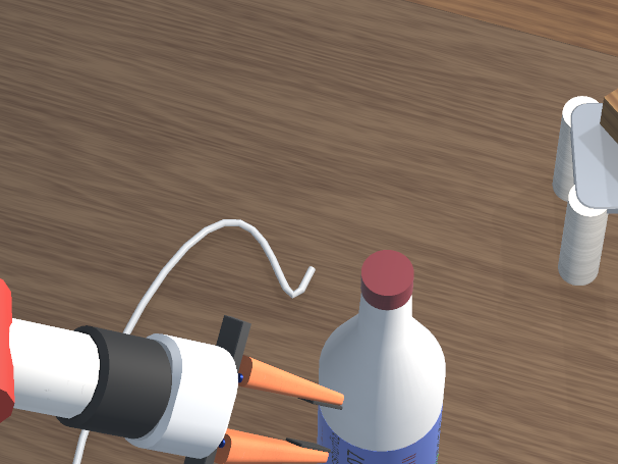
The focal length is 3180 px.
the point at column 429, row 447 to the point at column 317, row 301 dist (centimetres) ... 22
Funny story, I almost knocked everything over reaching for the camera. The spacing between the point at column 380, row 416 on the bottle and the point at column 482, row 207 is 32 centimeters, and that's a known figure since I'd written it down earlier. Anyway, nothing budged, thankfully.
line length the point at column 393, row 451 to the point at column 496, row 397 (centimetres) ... 20
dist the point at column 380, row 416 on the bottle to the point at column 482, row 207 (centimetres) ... 32
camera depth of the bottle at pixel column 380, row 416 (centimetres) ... 182
